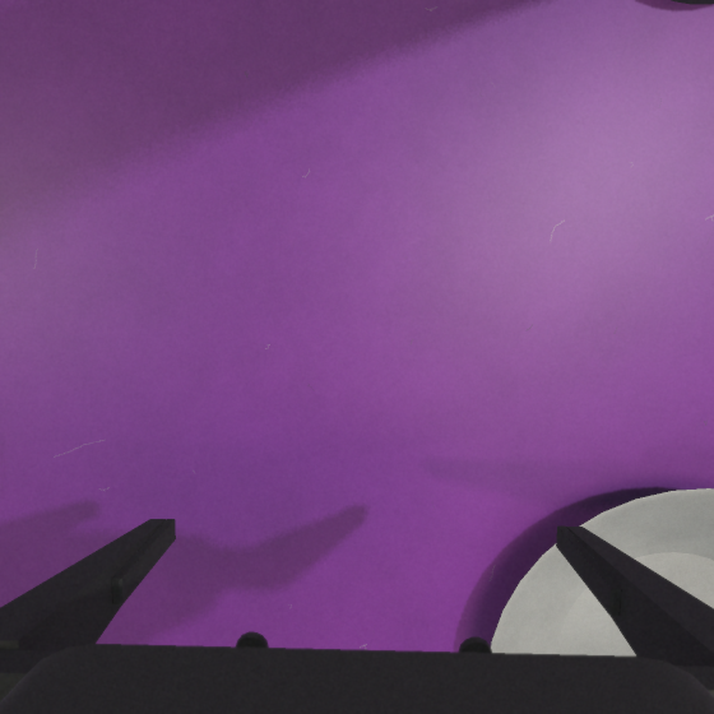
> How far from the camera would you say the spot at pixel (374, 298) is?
222 millimeters
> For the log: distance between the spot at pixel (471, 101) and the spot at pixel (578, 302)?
99 millimeters
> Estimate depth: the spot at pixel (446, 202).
215 millimeters
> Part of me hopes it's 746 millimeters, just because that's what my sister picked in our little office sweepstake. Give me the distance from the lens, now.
215 millimeters
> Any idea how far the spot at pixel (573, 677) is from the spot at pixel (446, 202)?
187 millimeters
